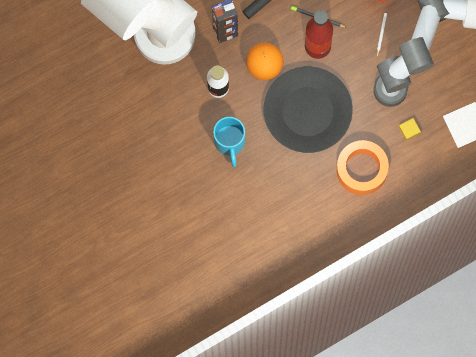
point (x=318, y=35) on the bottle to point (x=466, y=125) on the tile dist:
1.3 ft.
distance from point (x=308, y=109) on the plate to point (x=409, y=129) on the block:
0.8 ft.
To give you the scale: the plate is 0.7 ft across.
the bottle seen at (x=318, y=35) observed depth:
18.1 ft.
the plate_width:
0.7 ft.
